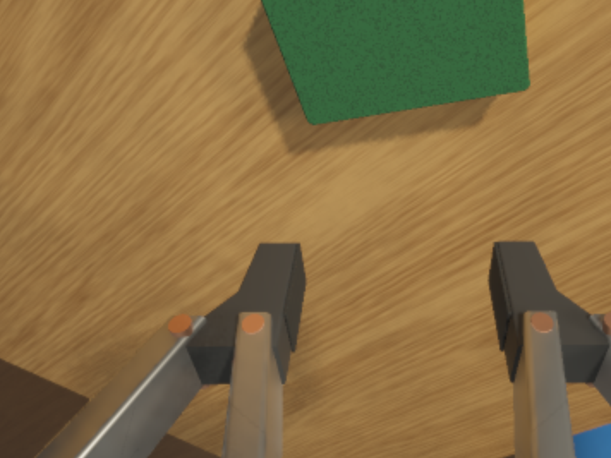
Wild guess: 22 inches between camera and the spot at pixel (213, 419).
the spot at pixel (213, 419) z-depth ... 21 inches
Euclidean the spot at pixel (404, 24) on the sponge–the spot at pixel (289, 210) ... 6 inches
